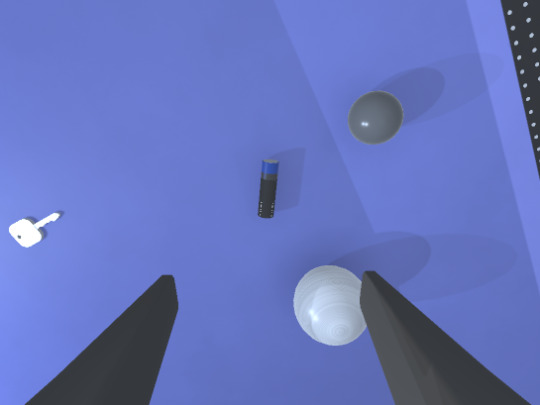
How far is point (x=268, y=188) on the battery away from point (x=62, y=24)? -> 200 millimeters
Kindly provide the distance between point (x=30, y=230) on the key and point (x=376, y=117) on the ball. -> 316 millimeters
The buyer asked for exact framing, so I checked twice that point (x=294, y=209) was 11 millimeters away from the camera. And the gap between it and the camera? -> It looks closer to 269 millimeters, so I'd double-check that 11 millimeters.
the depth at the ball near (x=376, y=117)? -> 205 millimeters
